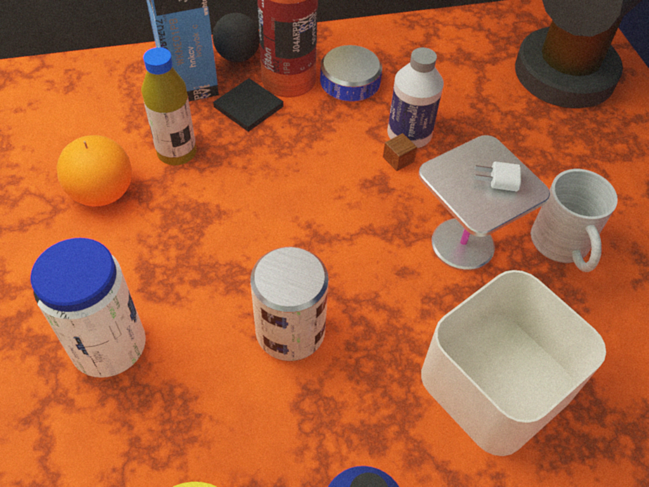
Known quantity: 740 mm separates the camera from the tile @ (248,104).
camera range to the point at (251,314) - 600 mm
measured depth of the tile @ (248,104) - 740 mm
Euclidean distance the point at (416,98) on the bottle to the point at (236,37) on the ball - 221 mm
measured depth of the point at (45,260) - 486 mm
